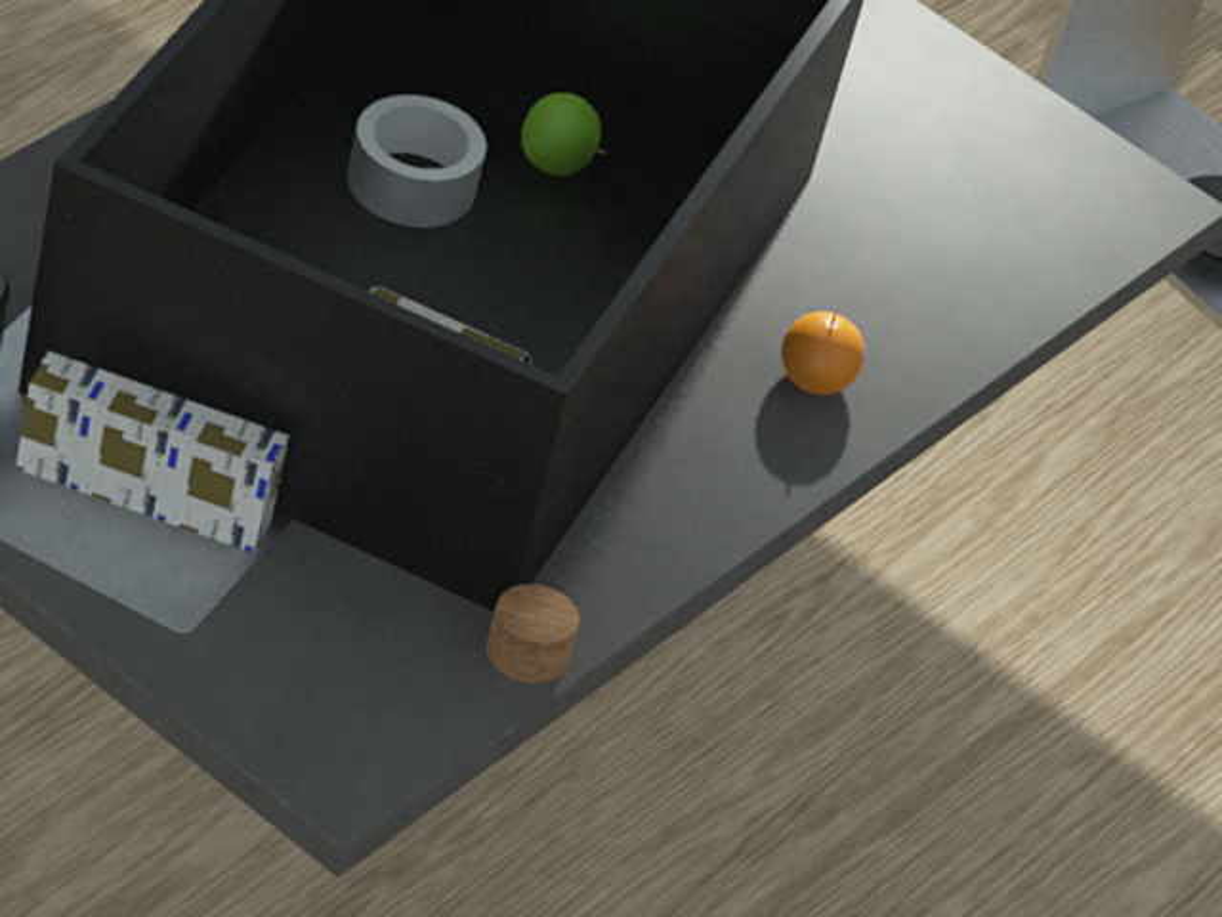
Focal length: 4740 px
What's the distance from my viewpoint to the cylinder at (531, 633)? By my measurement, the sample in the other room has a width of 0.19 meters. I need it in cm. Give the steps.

Physical size ≈ 5.6 cm
Edges: (494, 623), (571, 644)
Apparent size = √((571 - 494)² + (644 - 623)²) = 80 px
Distance = focal length × physical size / apparent size = 4740 × 5.6 / 80 = 331.8 cm
